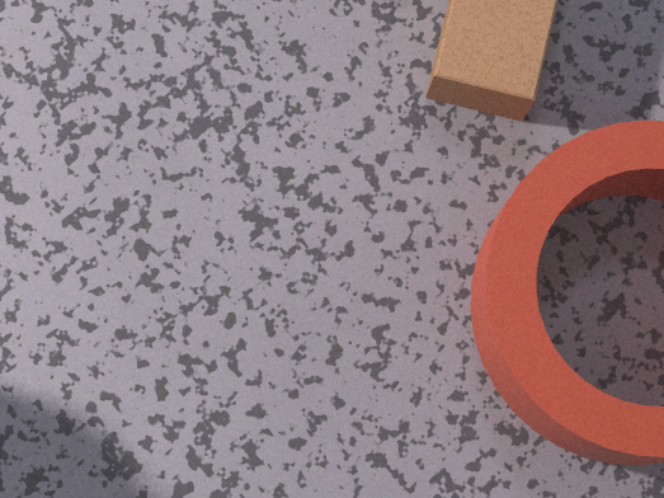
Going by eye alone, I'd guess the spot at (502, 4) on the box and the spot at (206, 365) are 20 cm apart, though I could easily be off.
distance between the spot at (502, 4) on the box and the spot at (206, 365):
15.6 cm
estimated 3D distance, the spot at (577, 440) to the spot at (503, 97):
11.6 cm
